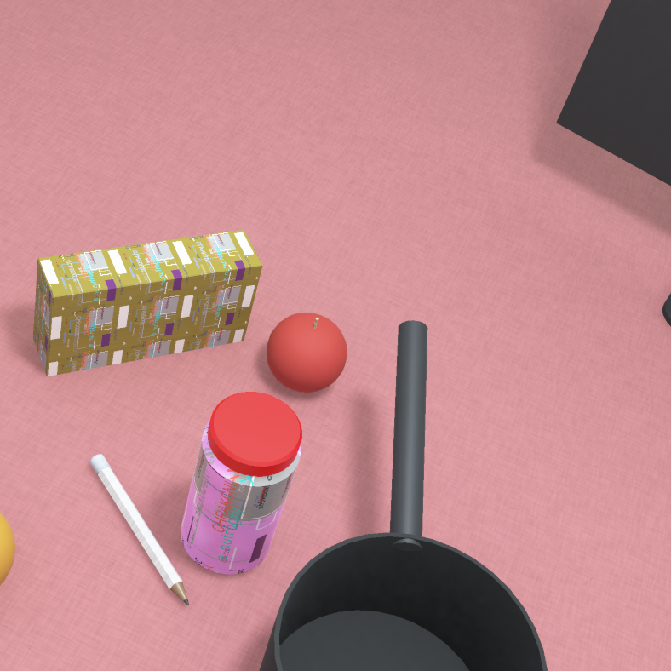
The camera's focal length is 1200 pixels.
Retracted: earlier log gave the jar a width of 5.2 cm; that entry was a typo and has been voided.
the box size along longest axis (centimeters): 17.1
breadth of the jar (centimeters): 6.2
